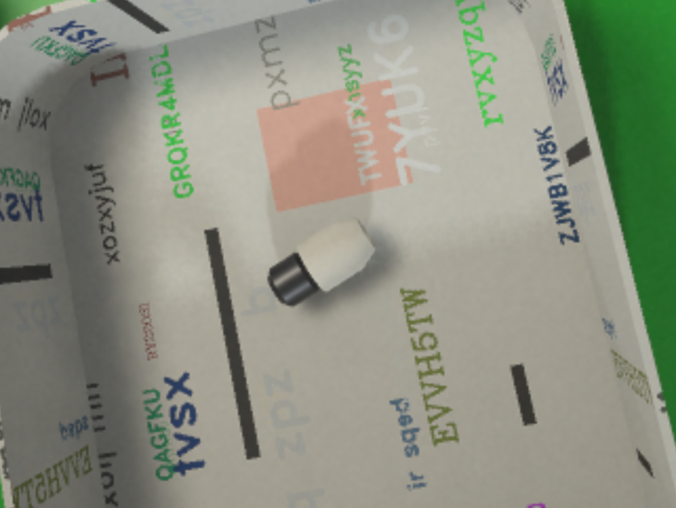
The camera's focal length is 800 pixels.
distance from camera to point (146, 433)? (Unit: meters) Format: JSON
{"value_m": 0.282}
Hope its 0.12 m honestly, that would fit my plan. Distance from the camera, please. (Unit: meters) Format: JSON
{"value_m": 0.282}
